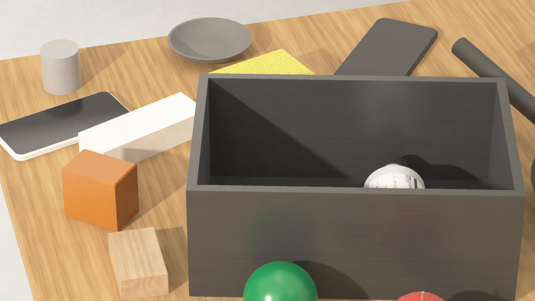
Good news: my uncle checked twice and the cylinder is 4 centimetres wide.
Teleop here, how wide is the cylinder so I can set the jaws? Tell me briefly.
4 centimetres
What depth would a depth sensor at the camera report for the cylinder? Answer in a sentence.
That's 174 centimetres.
